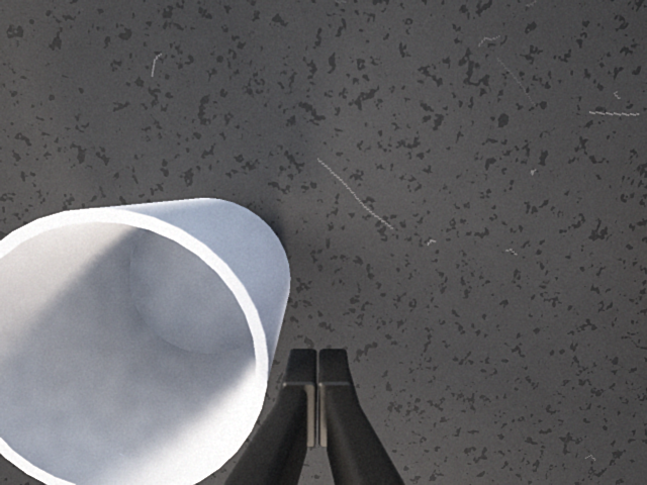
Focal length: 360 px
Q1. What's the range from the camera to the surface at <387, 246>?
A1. It's about 17.2 cm away.

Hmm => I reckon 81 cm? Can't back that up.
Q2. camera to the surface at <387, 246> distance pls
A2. I'd say 17.2 cm.

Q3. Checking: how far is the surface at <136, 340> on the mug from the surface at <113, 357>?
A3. 1.8 cm

